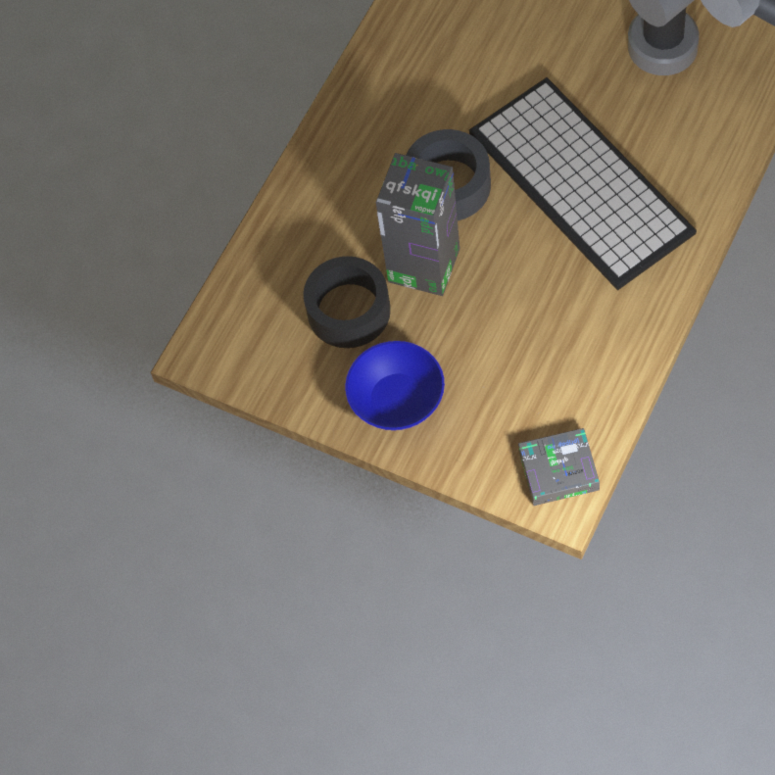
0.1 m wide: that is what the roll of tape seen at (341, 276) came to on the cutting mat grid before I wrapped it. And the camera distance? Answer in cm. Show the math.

Physical size = 10.0 cm (as stated)
Edge pixels: (305, 310), (388, 293)
Apparent size = √((388 - 305)² + (310 - 293)²) = 85 px
Focal length ≈ 2140 px
Distance from the camera = focal length × physical size / apparent size = 2140 × 10.0 / 85 = 251.8 cm
